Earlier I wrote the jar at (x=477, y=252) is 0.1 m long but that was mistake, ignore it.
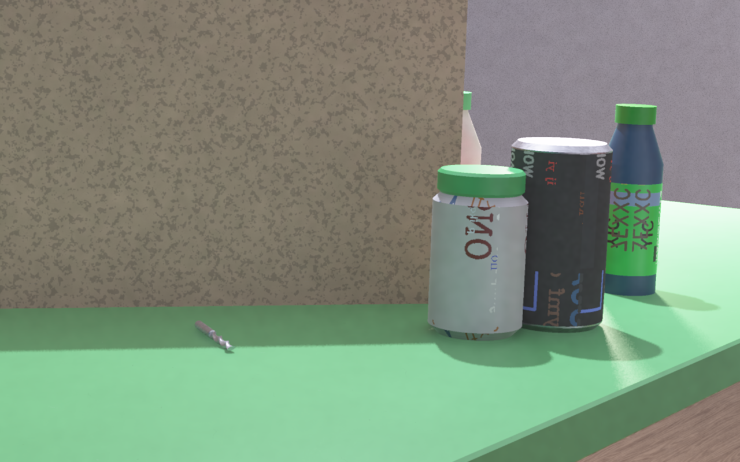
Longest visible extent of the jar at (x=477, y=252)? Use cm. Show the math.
Distance from the camera ≈ 92.4 cm
Edges: (474, 340), (481, 165)
Size in the image = √((481 - 474)² + (340 - 165)²) = 175 px
Focal length ≈ 1470 px
Actual size = distance from the camera × size in the image / focal length = 92.4 × 175 / 1470 = 11.0 cm
